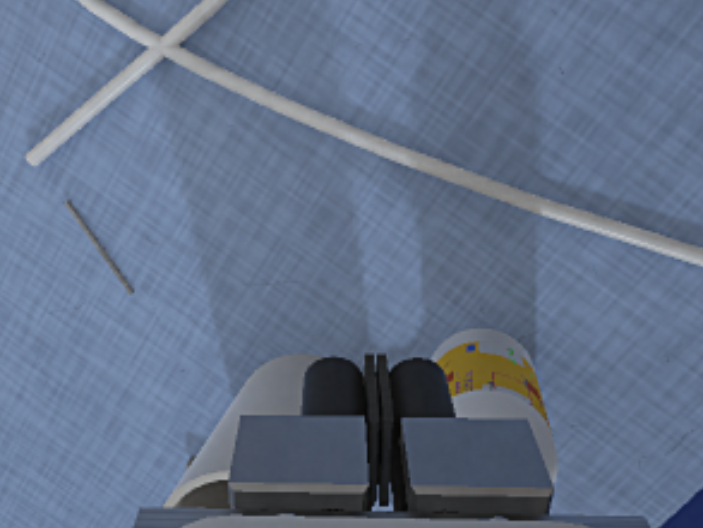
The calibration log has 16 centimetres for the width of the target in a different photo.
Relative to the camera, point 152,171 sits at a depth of 29.8 centimetres.
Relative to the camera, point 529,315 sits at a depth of 29.1 centimetres.
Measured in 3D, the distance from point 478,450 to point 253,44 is 20.7 centimetres.
